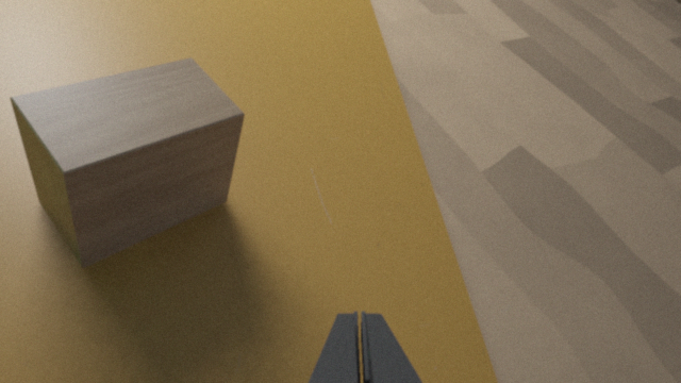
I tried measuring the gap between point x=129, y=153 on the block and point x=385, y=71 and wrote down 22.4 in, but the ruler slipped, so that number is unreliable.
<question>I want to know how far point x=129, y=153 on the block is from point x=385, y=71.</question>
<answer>8.4 in</answer>
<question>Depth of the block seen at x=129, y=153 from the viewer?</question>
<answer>5.5 in</answer>
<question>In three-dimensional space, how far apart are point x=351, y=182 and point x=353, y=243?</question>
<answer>1.5 in</answer>
